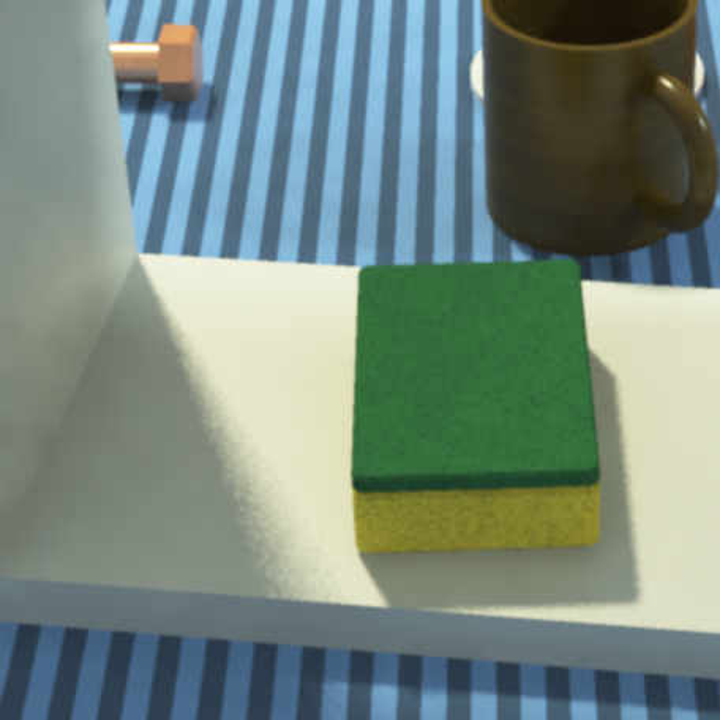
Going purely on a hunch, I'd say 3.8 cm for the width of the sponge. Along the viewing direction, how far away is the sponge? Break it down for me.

True size ≈ 6.7 cm
Edges: (353, 409), (592, 402)
Size in pixels = √((592 − 353)² + (409 − 402)²) = 239 px
Focal length ≈ 2370 px
Distance = focal length × true size / size in pixels = 2370 × 6.7 / 239 = 66.4 cm
